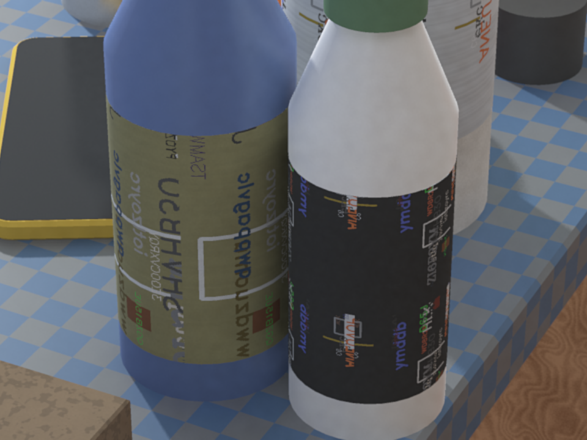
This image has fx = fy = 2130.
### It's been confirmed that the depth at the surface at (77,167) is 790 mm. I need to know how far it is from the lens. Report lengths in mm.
790 mm.

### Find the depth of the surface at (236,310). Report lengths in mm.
Approximately 667 mm.

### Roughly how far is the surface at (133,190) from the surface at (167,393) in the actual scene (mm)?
Approximately 74 mm.

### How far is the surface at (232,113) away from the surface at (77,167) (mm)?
Approximately 174 mm.

